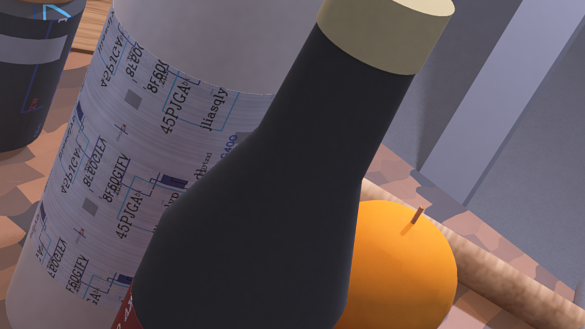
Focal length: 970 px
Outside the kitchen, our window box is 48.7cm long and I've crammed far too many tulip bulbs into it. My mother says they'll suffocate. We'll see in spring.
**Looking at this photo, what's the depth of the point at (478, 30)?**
305.9cm

